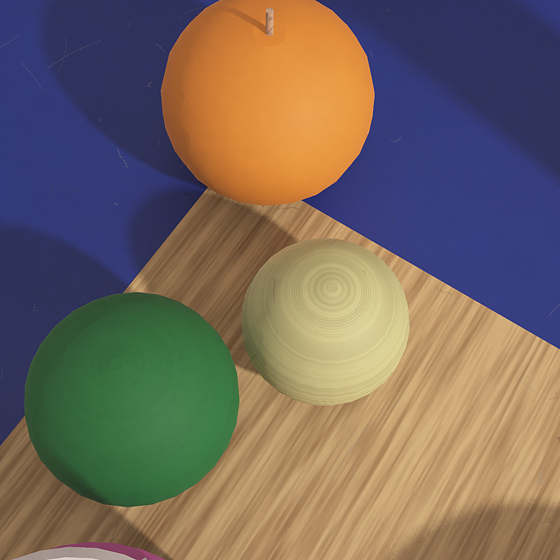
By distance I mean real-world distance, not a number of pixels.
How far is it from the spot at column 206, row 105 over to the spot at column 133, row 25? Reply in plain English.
Just about 115 mm.
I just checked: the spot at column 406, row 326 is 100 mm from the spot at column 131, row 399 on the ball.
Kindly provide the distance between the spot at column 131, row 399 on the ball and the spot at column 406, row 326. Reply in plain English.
It comes to 100 mm.
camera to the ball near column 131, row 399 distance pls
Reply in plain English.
236 mm from the camera.
